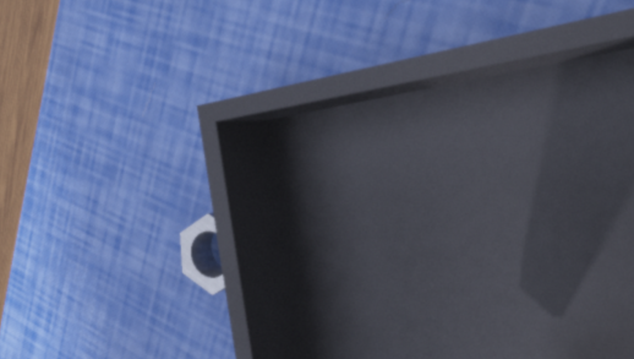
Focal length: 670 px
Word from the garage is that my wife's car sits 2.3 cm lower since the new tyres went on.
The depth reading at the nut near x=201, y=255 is 15.5 cm.
